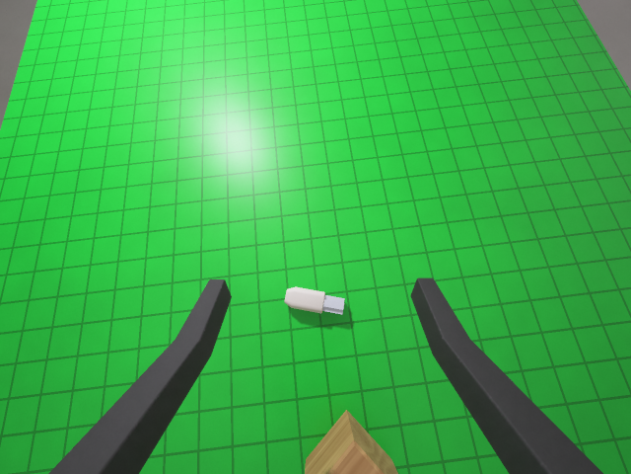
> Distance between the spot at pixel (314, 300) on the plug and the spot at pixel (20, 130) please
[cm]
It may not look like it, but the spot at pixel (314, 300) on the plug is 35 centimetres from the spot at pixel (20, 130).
35 centimetres
